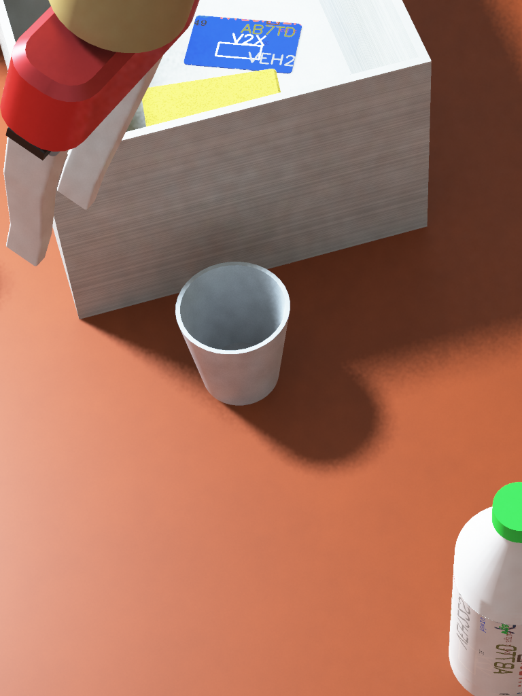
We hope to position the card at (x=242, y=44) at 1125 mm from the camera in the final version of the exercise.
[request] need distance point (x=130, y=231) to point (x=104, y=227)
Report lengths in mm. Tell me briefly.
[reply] About 20 mm.
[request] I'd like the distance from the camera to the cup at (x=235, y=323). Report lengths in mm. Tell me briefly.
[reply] Maybe 1222 mm.
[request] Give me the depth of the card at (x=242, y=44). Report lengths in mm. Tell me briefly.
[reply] Somewhere near 1401 mm.
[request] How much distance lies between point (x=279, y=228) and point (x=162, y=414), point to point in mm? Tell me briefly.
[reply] 155 mm
